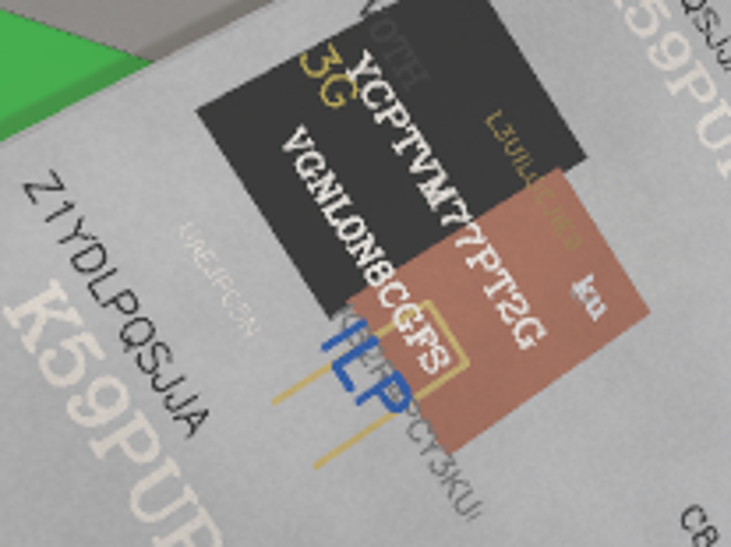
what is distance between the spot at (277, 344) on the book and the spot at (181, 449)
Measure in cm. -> about 1.7 cm
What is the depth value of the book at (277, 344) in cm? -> about 13.9 cm
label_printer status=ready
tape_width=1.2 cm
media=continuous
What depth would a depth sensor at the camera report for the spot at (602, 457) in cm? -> about 14.8 cm
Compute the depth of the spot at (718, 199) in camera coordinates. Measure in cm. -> about 16.1 cm
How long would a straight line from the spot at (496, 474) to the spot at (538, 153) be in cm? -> about 4.3 cm
